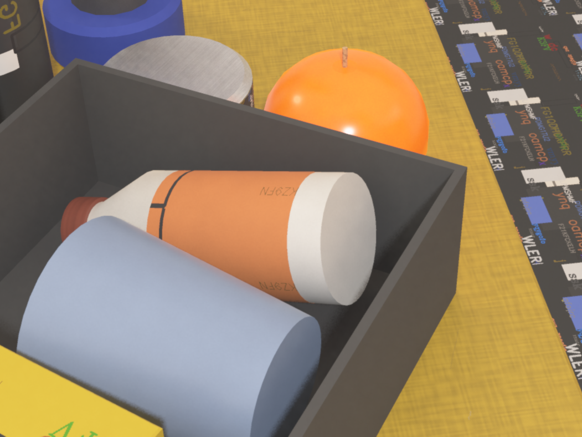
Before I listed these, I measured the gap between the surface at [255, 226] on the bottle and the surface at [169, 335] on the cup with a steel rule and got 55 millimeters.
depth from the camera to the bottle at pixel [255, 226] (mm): 353
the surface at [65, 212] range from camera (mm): 401
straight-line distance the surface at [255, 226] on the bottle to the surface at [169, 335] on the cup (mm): 55
